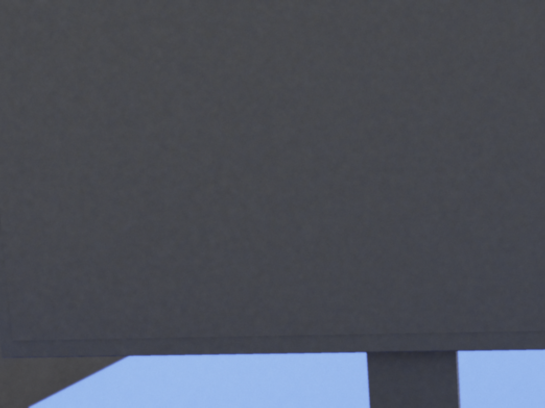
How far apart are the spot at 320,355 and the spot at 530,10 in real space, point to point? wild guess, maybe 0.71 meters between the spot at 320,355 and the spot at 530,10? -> Approx. 0.61 meters
